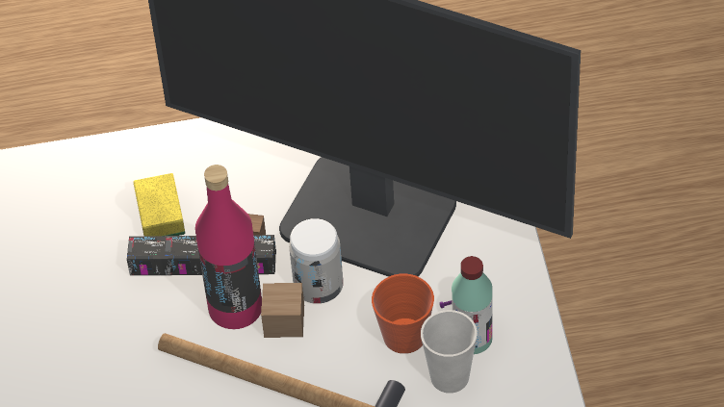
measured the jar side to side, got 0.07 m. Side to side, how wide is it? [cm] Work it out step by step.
Physical span = 7.0 cm (your figure)
So the width is 7.0 cm.
